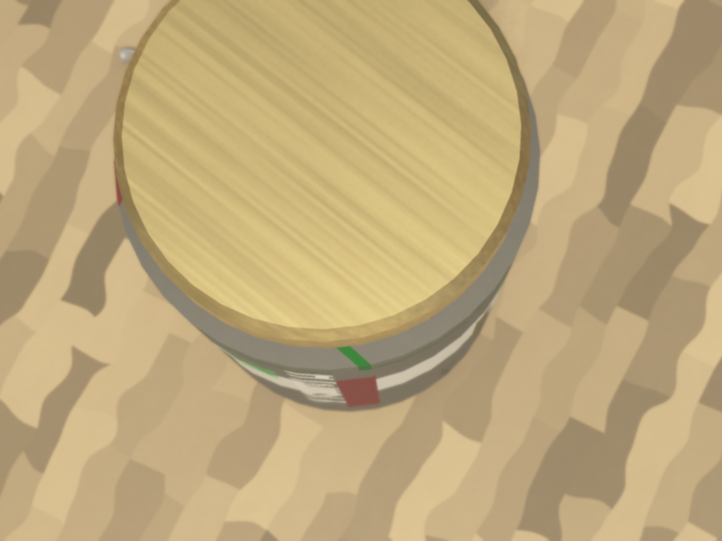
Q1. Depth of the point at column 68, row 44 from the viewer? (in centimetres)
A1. 42.6 centimeters.

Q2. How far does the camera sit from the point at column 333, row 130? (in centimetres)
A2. 26.5 centimeters.

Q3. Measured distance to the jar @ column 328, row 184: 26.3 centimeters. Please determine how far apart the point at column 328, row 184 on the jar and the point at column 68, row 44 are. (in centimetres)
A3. 18.7 centimeters.

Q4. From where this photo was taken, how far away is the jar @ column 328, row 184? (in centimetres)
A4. 26.3 centimeters.

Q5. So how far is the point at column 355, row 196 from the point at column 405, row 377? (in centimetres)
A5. 7.7 centimeters.

